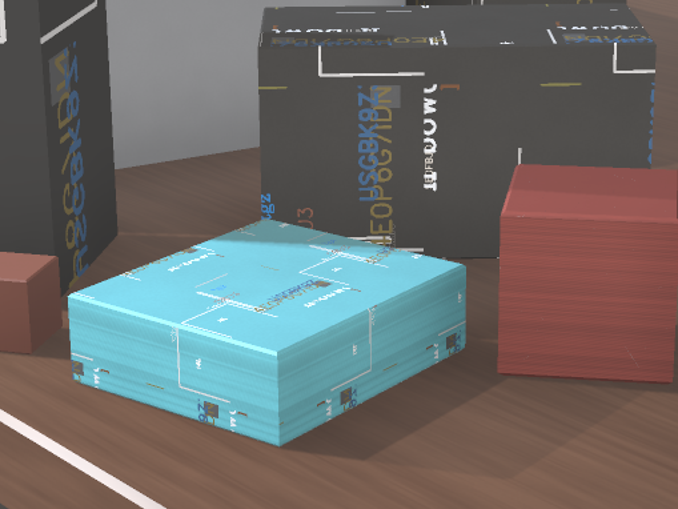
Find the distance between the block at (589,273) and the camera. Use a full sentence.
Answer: The camera is separated from the block at (589,273) by 0.525 m.
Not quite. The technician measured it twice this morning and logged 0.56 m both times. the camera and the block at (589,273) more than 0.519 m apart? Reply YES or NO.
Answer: YES
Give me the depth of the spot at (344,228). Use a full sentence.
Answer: The distance from the camera to the spot at (344,228) is 0.674 m.
